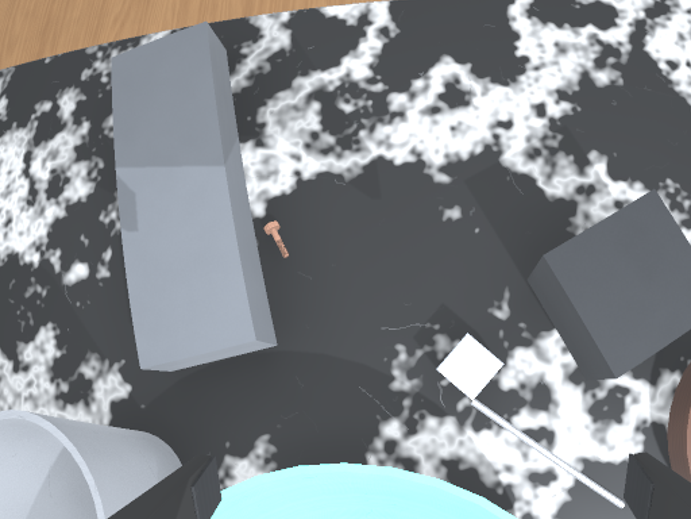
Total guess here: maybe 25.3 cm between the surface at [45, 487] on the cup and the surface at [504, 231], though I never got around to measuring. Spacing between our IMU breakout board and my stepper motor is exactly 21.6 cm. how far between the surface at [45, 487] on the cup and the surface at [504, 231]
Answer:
Looks like 24 cm.
